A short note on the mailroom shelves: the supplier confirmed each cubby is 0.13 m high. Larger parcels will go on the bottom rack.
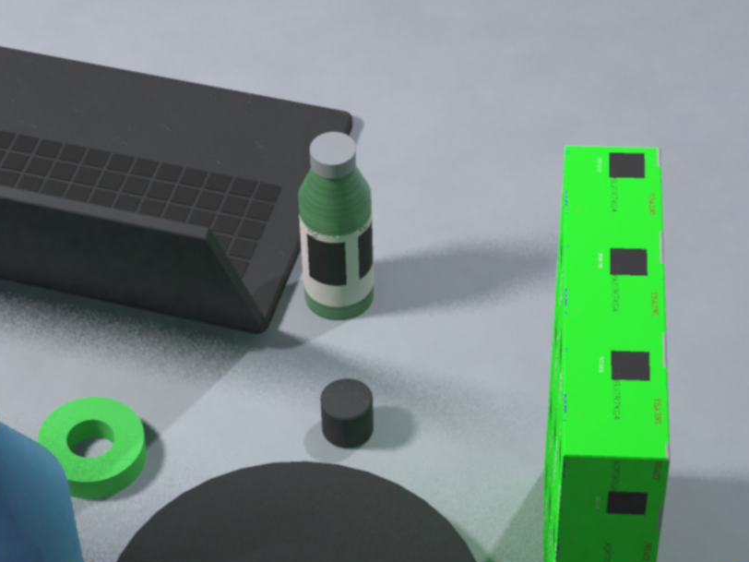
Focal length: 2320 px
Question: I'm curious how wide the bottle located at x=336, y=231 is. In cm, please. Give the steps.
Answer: Depth ~ 154.7 cm
Endpoints: (300, 227), (372, 225)
Span in pixels = sqrt((372 - 300)**2 + (227 - 225)**2) = 72 px
Physical span = depth * span in pixels / focal length = 154.7 * 72 / 2320 = 4.8 cm
